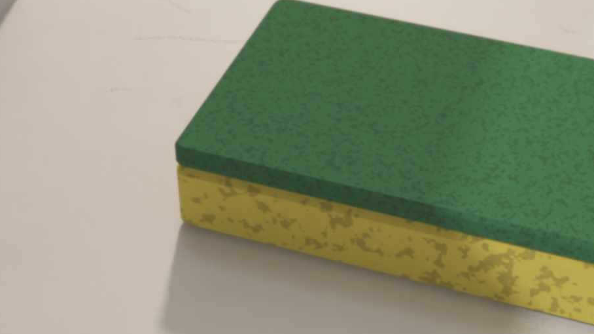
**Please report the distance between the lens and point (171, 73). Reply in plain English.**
The distance from the camera to point (171, 73) is 40.5 centimeters.

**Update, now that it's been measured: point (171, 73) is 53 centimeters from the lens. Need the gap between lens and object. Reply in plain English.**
Point (171, 73) sits 53 centimeters from the camera.

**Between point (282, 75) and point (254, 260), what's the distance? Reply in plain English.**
From point (282, 75) to point (254, 260) it is 6.2 centimeters.

